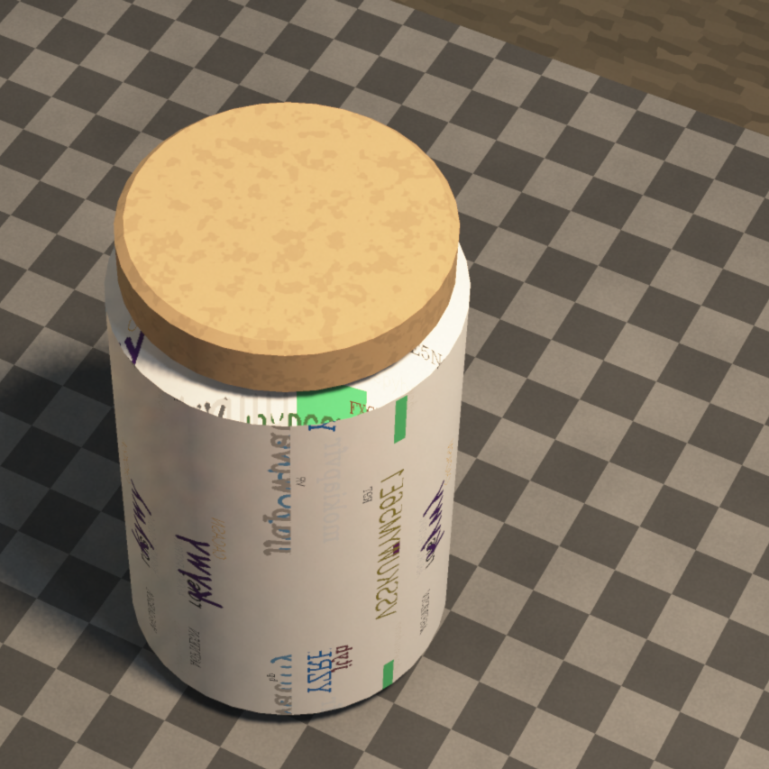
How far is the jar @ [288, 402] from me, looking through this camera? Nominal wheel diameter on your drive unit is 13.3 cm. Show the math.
True size ≈ 7.3 cm
Opposite edges: (114, 395), (459, 421)
Size in the image = √((459 − 114)² + (421 − 395)²) = 346 px
Focal length ≈ 2490 px
Depth = focal length × true size / size in the image = 2490 × 7.3 / 346 = 52.5 cm
